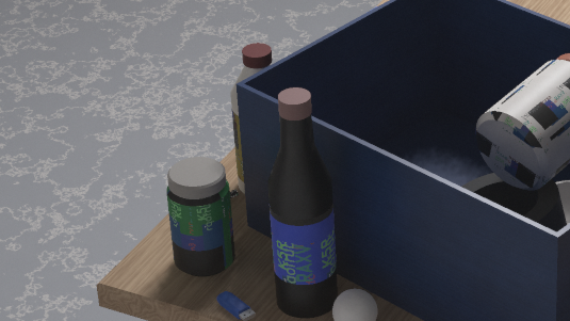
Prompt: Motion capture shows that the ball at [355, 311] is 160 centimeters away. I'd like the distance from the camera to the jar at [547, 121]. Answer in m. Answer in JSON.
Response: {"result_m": 1.61}

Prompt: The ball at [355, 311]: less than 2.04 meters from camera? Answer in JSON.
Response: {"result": true}

